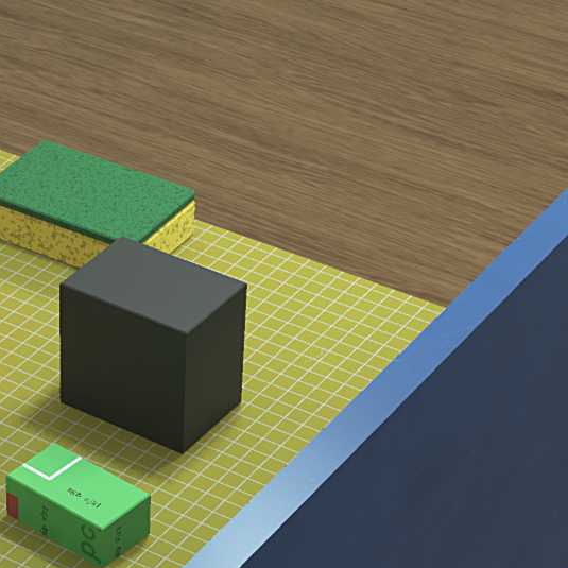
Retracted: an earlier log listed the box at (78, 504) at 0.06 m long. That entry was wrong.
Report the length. about 0.07 m
